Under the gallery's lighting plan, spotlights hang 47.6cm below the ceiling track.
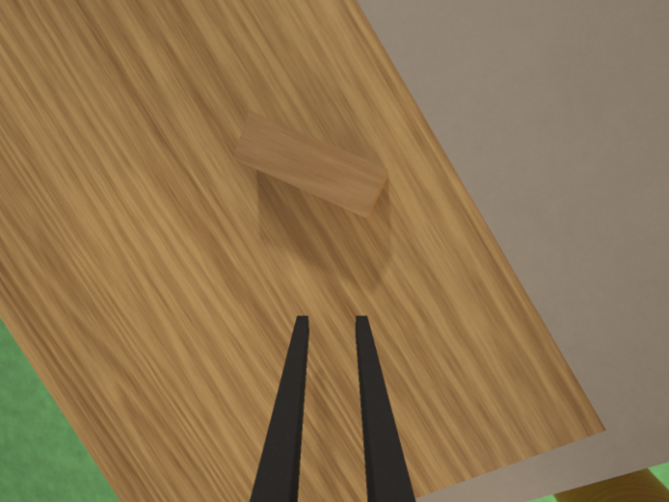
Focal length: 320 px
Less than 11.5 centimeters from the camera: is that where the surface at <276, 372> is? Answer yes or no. No
